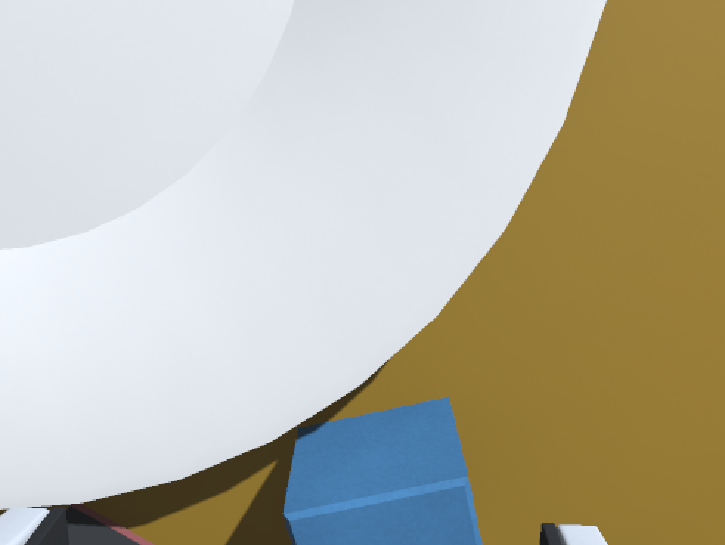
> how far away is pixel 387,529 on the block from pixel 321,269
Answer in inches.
about 1.8 inches
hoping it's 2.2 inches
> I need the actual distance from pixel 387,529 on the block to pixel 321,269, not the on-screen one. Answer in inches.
about 1.8 inches
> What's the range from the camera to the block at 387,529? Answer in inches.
about 4.8 inches
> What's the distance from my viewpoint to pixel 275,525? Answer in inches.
about 6.2 inches
